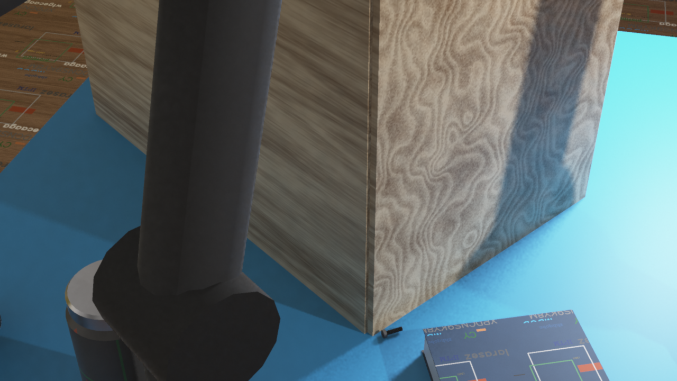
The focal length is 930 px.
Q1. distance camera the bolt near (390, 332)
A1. around 81.6 cm

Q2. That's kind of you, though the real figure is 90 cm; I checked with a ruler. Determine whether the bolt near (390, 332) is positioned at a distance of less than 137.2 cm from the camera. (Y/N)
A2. Y

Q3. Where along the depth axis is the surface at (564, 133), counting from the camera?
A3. around 97 cm

